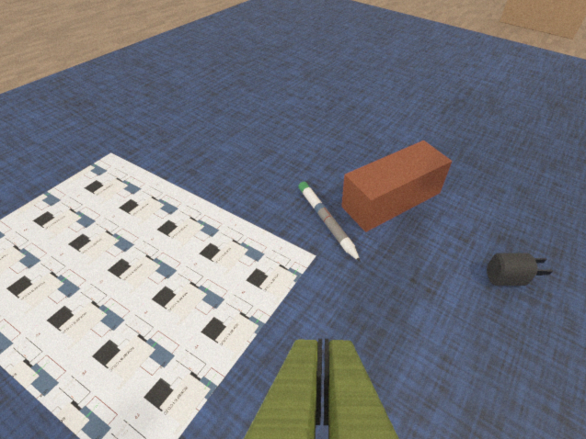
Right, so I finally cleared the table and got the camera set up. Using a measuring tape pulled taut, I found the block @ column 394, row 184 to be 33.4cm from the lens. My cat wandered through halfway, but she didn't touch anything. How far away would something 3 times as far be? That comes to 100.2cm.
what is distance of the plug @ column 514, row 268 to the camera The depth is 28.4cm.
